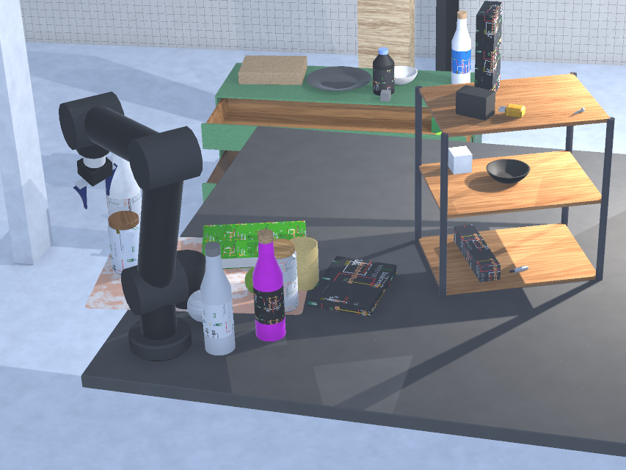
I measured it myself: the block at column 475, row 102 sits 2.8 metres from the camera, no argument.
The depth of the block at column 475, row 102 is 2.8 metres.
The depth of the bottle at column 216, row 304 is 2.7 metres.
